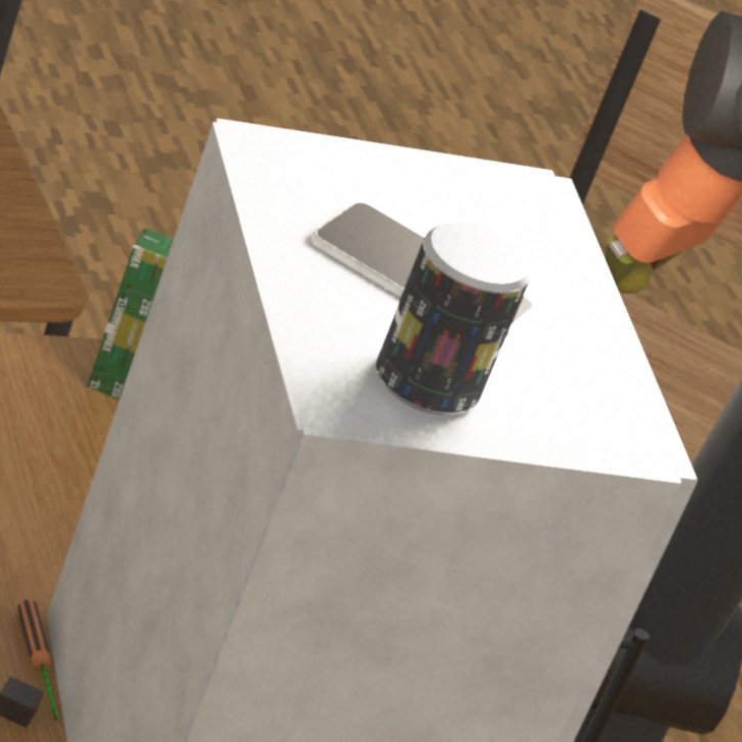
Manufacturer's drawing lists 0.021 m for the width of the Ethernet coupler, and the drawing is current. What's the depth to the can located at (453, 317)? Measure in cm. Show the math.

Actual size ≈ 7.3 cm
Edge pixels: (401, 297), (505, 339)
Apparent size = √((505 − 401)² + (339 − 297)²) = 112 px
Focal length ≈ 3200 px
Depth = focal length × actual size / apparent size = 3200 × 7.3 / 112 = 208.6 cm
